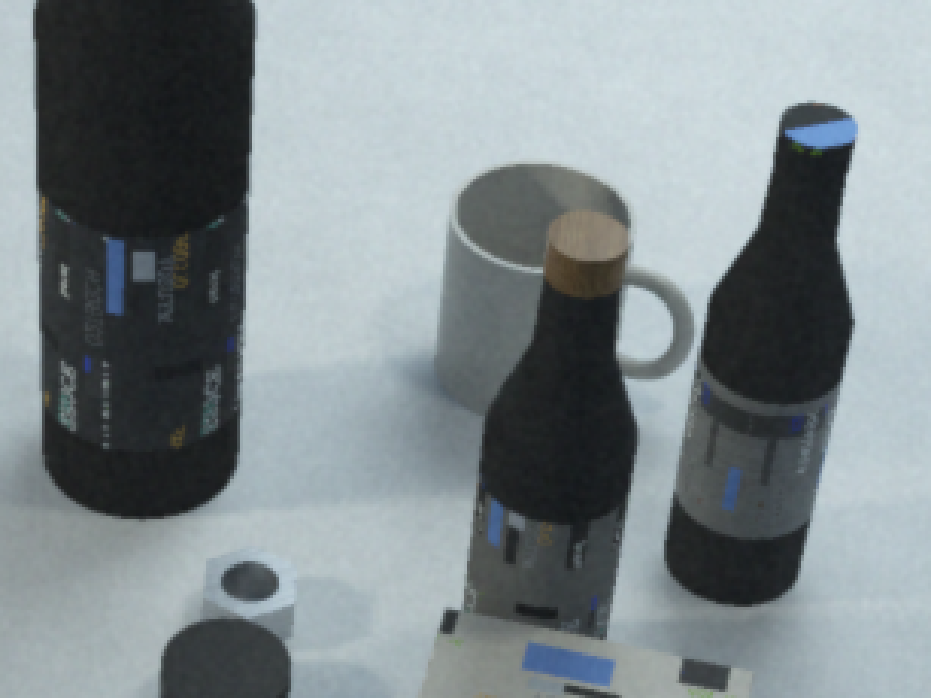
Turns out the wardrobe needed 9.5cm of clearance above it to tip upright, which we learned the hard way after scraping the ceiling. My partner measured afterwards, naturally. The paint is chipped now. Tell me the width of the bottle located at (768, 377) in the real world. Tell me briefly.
Roughly 5.9cm.
